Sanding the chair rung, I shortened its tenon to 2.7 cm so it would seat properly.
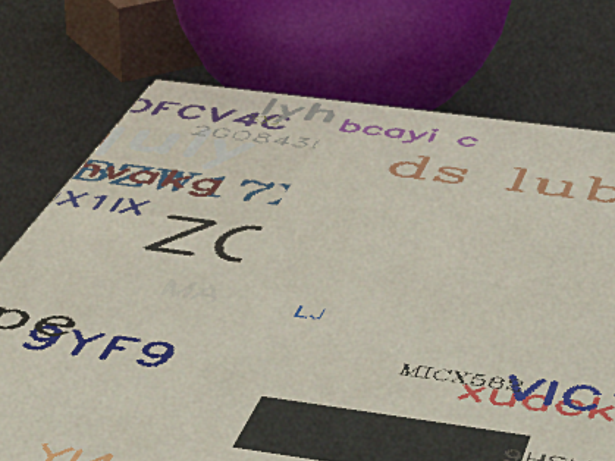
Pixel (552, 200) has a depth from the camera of 31 cm.
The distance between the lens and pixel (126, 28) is 39 cm.
